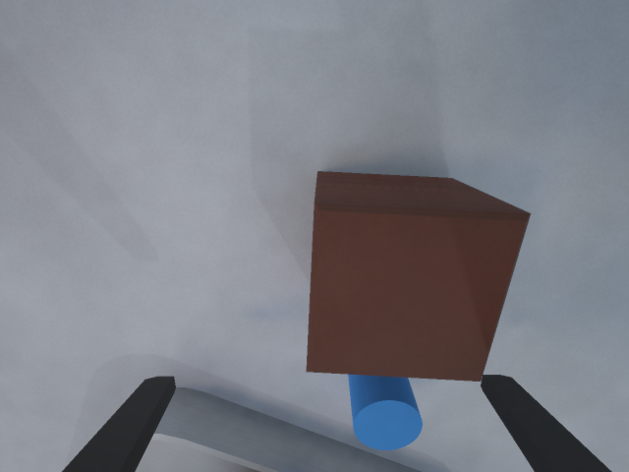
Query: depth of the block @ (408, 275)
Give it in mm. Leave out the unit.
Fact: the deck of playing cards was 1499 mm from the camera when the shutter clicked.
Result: 64
